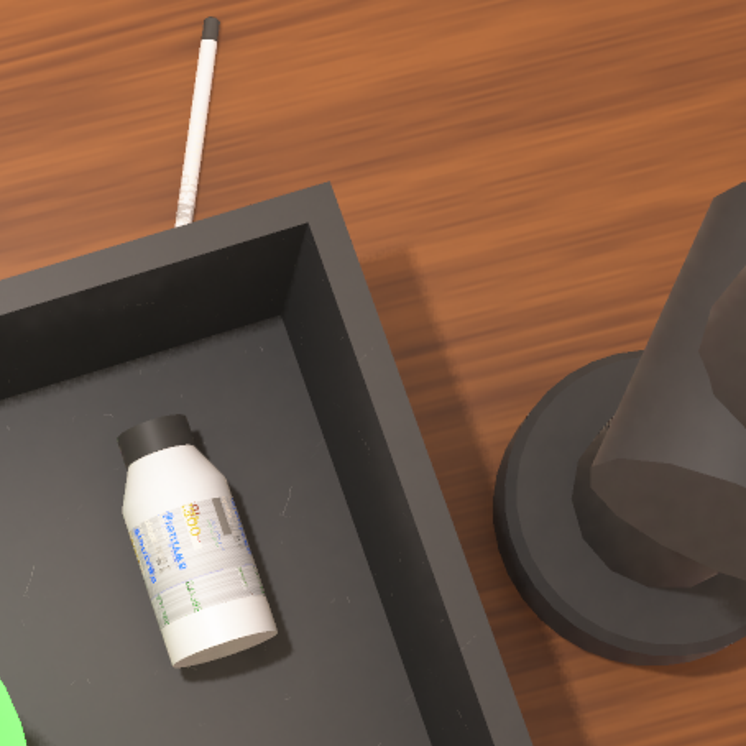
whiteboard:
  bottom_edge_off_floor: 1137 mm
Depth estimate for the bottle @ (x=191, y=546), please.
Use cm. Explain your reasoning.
Physical span ≈ 9.9 cm
Opposite edges: (149, 420), (226, 654)
Span in pixels = √((226 - 149)² + (654 - 420)²) = 246 px
Focal length ≈ 2270 px
Depth = focal length · physical span / span in pixels = 2270 · 9.9 / 246 = 91.4 cm
